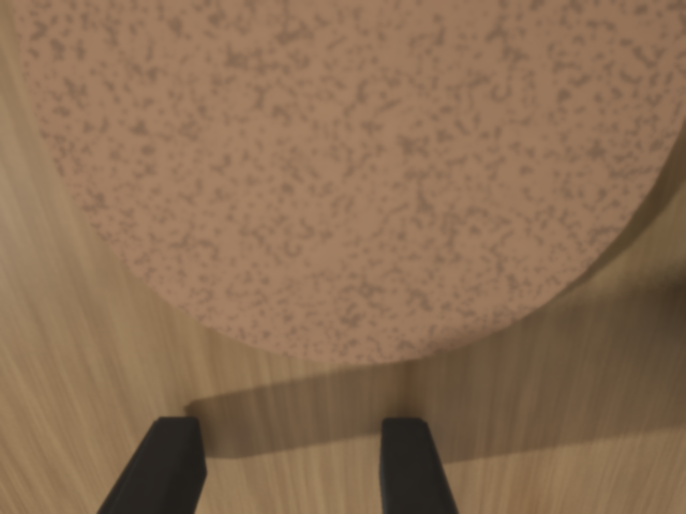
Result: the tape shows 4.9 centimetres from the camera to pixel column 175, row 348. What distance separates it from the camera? 4.9 centimetres
